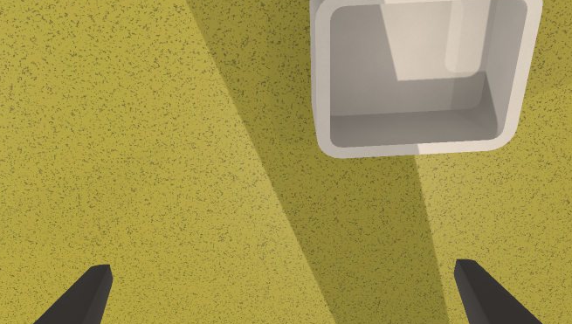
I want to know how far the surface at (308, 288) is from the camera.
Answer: 33.9 cm.
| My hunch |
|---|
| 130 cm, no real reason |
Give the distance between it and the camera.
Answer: 33.9 cm.
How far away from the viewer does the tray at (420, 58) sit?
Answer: 25.2 cm.
